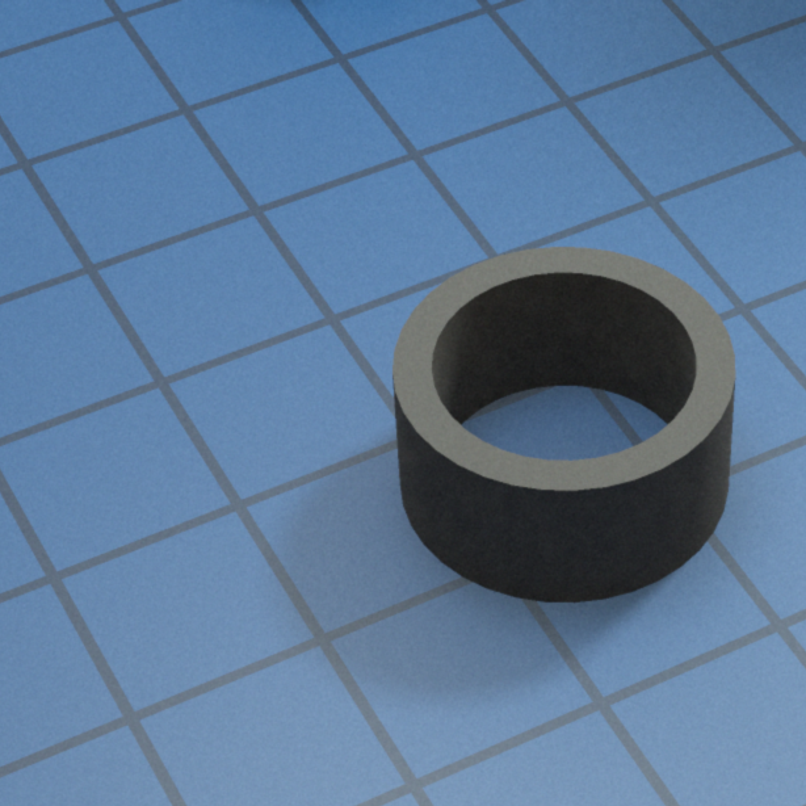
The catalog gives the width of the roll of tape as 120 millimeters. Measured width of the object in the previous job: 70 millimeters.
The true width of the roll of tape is 120 millimeters.
